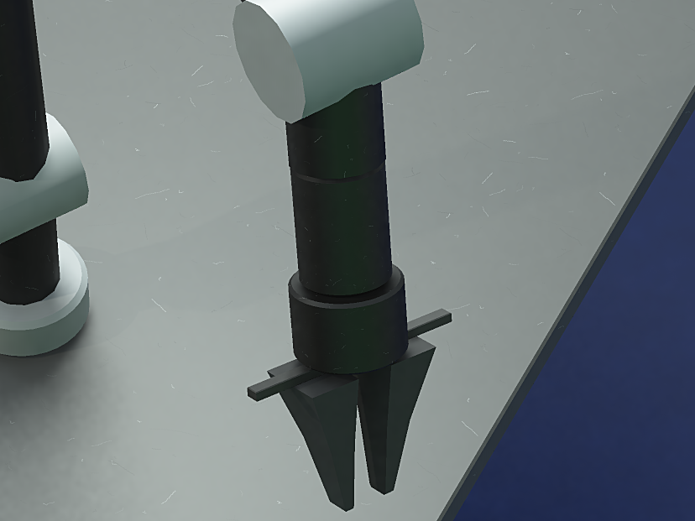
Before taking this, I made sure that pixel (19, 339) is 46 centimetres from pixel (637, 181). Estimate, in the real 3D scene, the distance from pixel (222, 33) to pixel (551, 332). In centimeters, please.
Straight line: 37 centimetres.
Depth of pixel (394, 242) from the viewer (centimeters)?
That's 210 centimetres.
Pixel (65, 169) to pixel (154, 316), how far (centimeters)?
Straight line: 16 centimetres.
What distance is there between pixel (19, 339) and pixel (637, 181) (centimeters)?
46 centimetres, going by the figure you gave.
